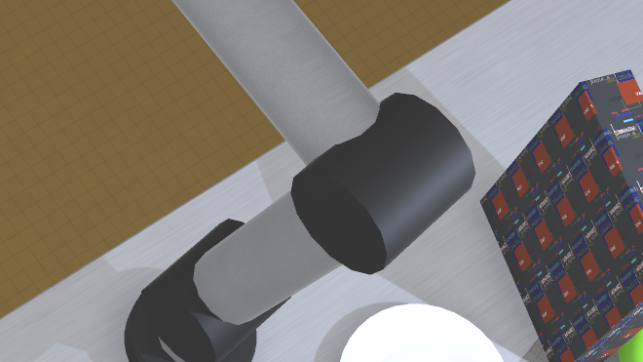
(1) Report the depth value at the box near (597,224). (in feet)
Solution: 6.4
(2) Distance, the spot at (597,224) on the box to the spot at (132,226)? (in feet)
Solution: 3.4
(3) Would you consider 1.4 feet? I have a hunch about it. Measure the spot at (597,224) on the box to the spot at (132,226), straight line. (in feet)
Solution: 3.4
